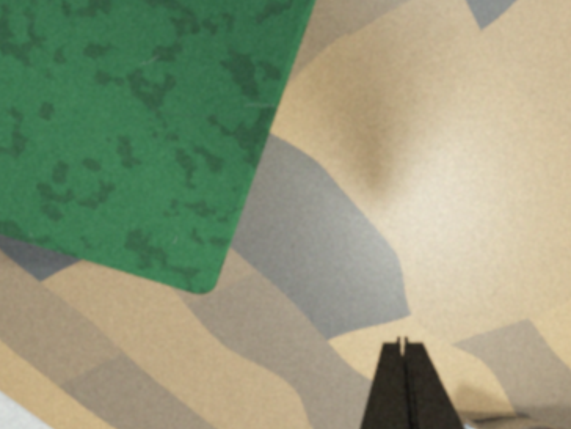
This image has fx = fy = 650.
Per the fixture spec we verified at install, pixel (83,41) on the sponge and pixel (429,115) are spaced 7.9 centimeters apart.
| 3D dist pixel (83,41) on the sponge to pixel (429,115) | 7.9 centimeters |
